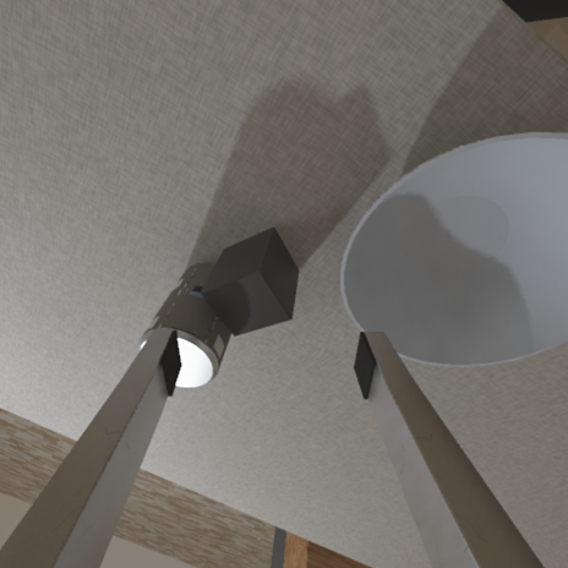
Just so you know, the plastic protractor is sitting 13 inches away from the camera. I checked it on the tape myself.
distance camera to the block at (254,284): 9.9 inches
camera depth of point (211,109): 9.9 inches
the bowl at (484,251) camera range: 11.6 inches
